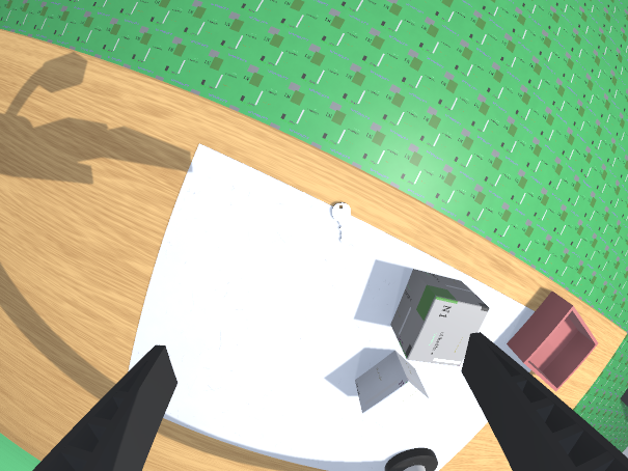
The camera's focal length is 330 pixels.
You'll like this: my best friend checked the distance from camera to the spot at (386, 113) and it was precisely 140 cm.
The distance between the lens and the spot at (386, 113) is 140 cm.
